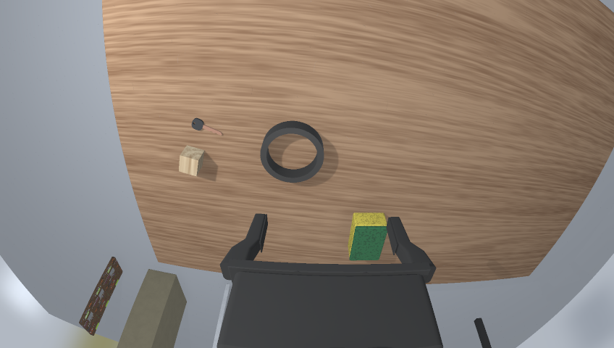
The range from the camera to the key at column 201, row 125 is 16.5 inches.
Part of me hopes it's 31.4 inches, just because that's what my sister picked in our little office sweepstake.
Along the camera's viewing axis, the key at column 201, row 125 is 16.5 inches out.
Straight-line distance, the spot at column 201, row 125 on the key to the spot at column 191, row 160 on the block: 2.2 inches.
